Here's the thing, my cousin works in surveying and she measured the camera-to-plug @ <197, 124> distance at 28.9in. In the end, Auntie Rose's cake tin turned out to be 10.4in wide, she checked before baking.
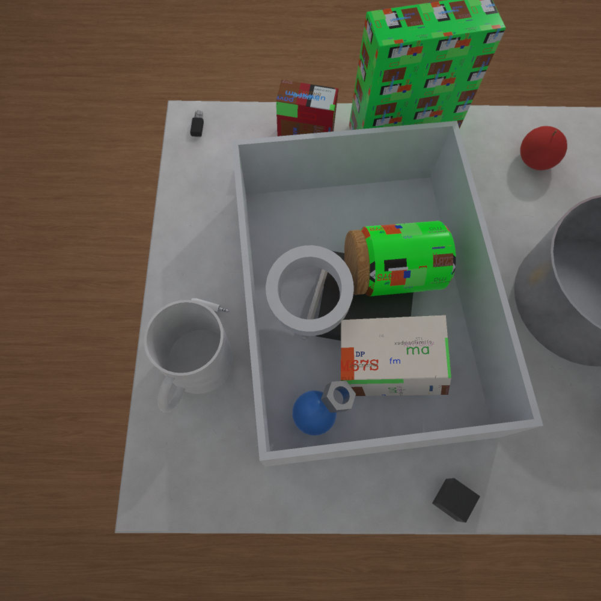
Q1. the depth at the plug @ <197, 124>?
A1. 28.9in.

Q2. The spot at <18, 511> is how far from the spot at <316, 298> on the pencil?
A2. ~45.2in.

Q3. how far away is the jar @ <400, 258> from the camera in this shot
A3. ~21.9in.

